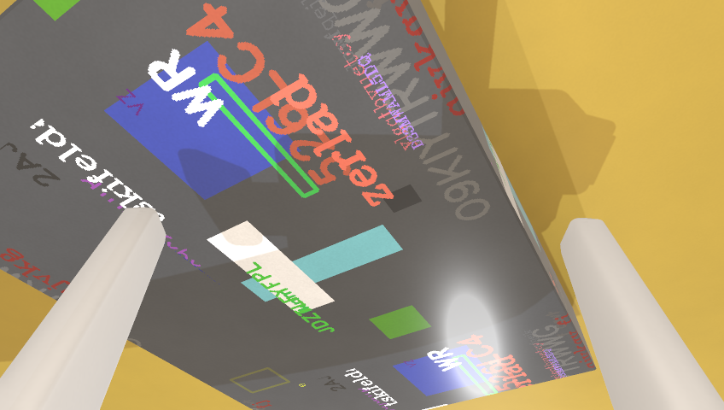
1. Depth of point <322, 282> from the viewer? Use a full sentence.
The camera is separated from point <322, 282> by 17 cm.
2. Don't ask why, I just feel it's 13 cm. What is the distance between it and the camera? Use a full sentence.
Point <322, 282> has a depth from the camera of 17 cm.
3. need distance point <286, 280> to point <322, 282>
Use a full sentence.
Measured point to point, point <286, 280> and point <322, 282> are 1.3 cm apart.
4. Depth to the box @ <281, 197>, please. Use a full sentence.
The depth at the box @ <281, 197> is 14.1 cm.
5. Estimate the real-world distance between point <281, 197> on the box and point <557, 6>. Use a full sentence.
As the crow flies, point <281, 197> on the box to point <557, 6> is 10 cm.
